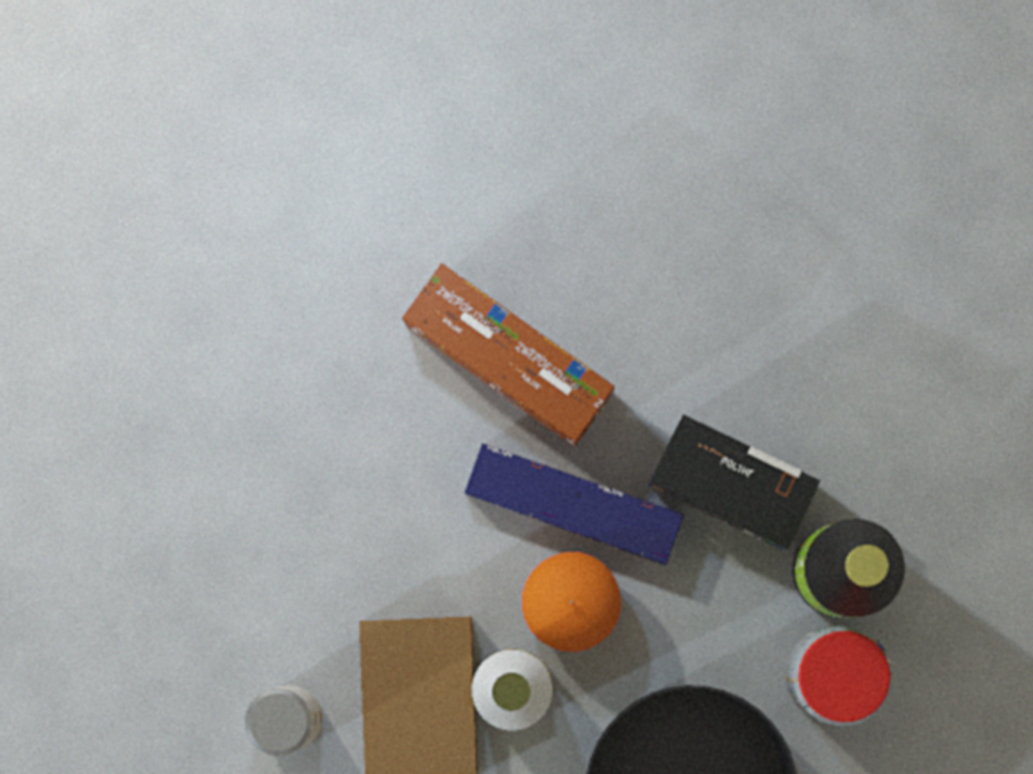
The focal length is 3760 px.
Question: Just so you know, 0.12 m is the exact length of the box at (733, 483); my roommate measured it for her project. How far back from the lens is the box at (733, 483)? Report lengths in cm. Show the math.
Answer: Physical size ~ 12.0 cm (your figure)
Opposite edges: (665, 449), (803, 516)
Apparent size = sqrt((803 - 665)**2 + (516 - 449)**2) = 153 px
Depth = focal length * physical size / apparent size = 3760 * 12.0 / 153 = 294.9 cm
